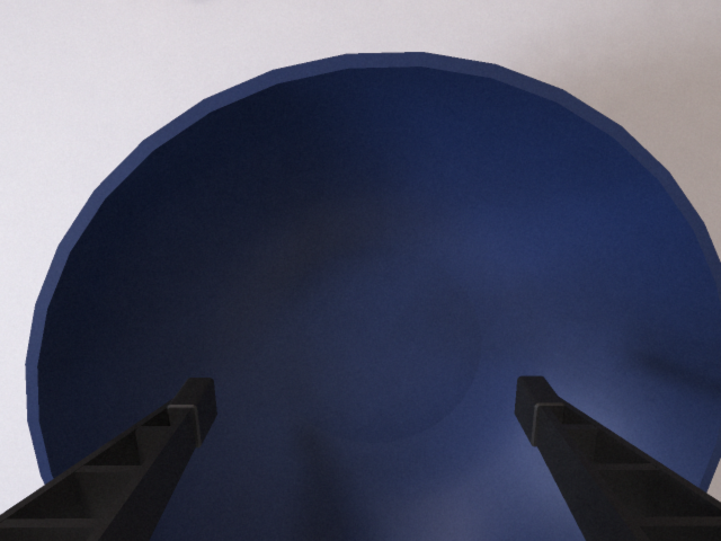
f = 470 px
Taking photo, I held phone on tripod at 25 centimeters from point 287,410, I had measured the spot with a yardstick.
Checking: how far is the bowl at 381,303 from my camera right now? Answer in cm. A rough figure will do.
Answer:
24 centimeters from the camera.
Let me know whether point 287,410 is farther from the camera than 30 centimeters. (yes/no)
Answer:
No.
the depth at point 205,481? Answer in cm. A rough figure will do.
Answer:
It's 23 centimeters away.
